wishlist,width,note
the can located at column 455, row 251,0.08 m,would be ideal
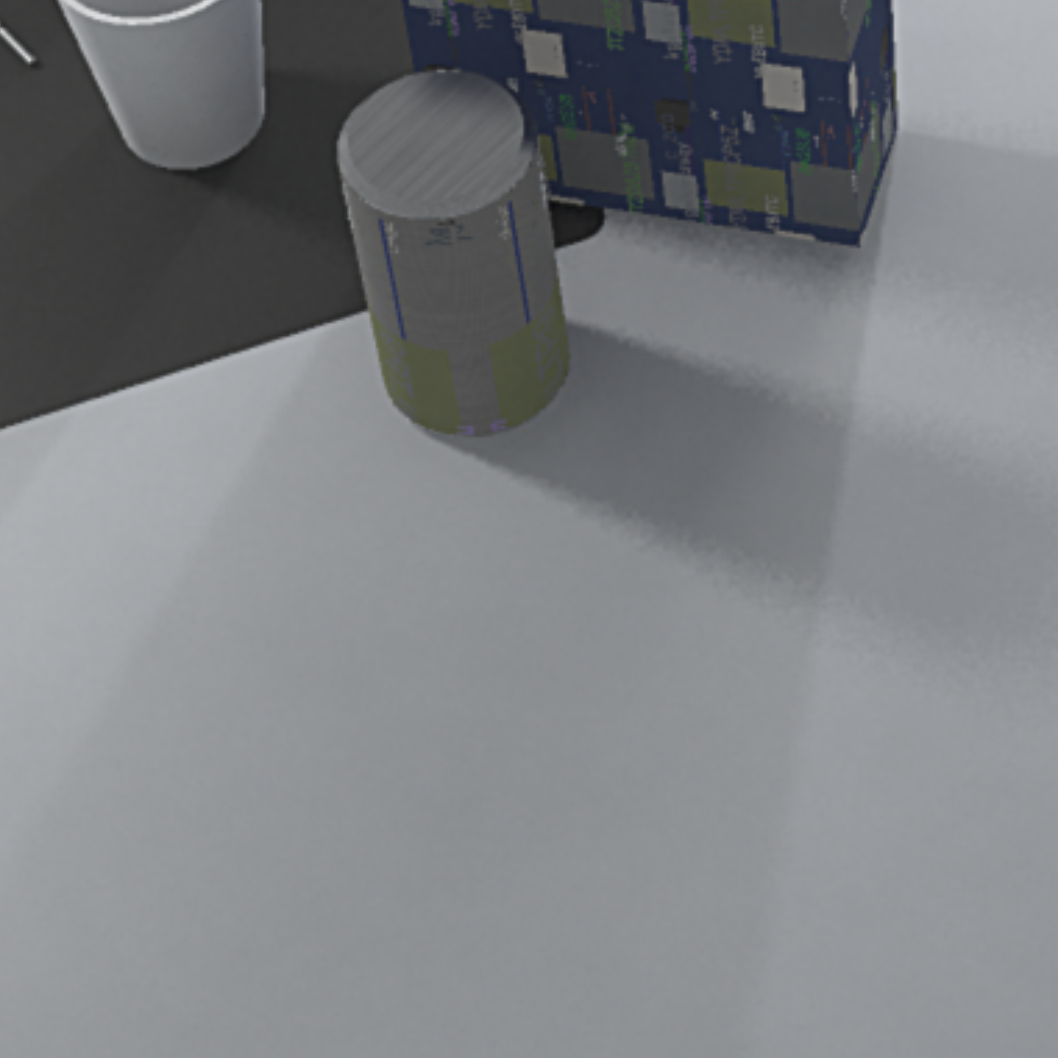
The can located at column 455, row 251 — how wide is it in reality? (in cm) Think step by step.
Distance from the camera ≈ 131.1 cm
Edge pixels: (359, 269), (552, 237)
Size in the image = √((552 − 359)² + (269 − 237)²) = 196 px
Focal length ≈ 3950 px
Physical size = distance from the camera × size in the image ÷ focal length = 131.1 × 196 ÷ 3950 = 6.5 cm
